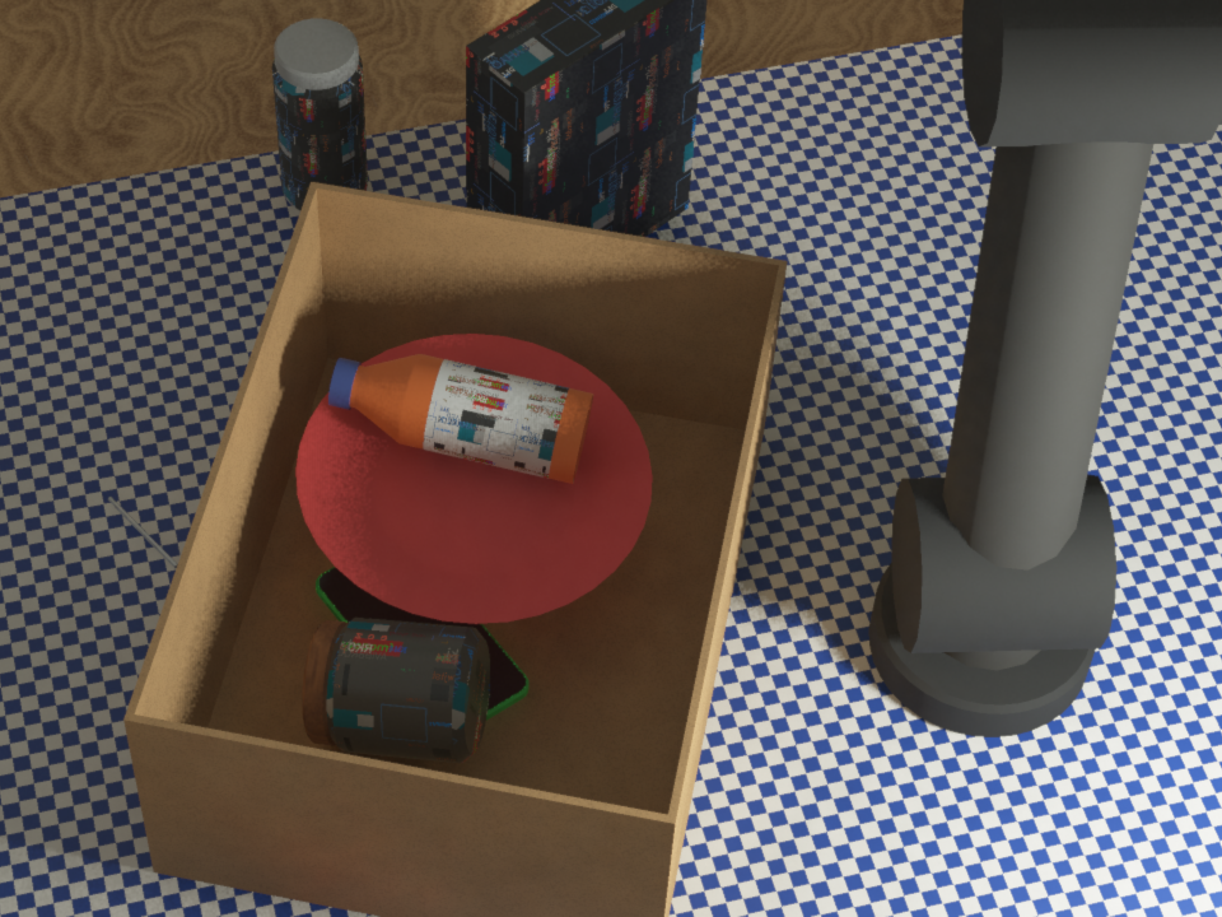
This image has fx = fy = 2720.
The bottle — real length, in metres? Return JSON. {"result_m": 0.16}
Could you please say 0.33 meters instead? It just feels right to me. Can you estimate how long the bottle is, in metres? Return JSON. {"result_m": 0.16}
